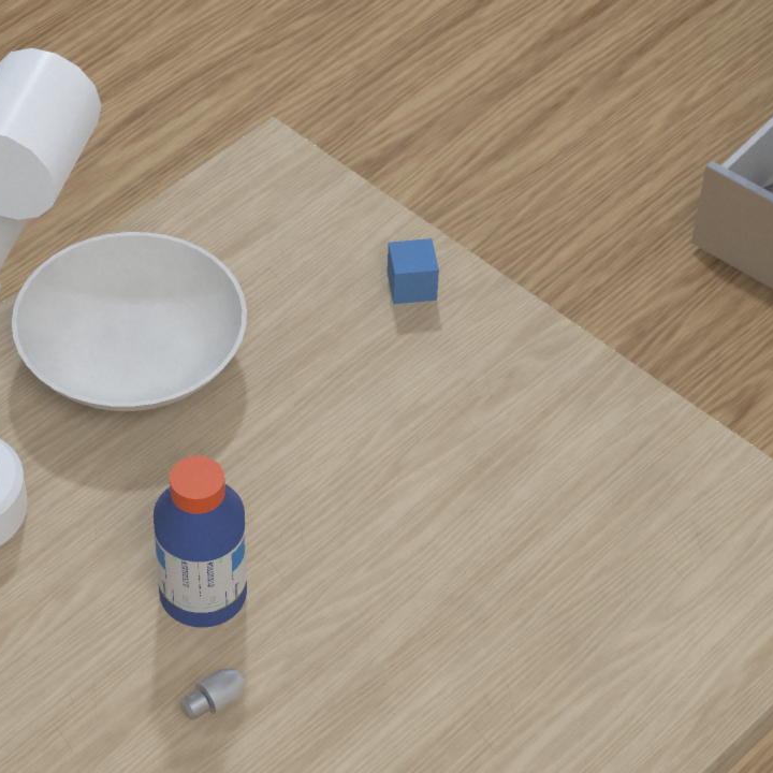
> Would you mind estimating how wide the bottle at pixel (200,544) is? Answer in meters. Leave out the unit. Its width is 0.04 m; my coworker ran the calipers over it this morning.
0.04
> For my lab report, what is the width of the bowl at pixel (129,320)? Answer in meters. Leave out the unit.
0.12
